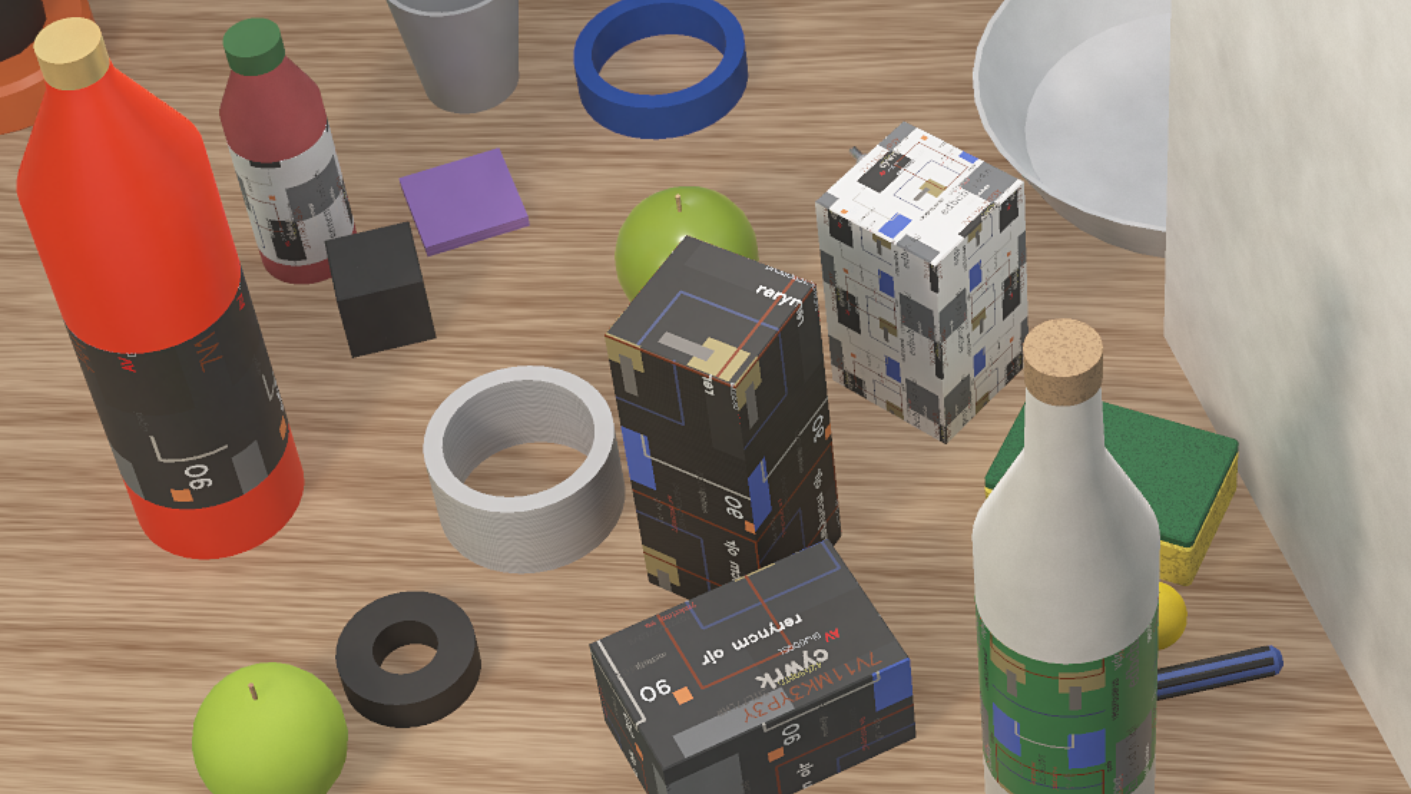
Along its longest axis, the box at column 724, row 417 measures 16 cm.
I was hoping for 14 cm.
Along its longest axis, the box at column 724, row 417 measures 16 cm.
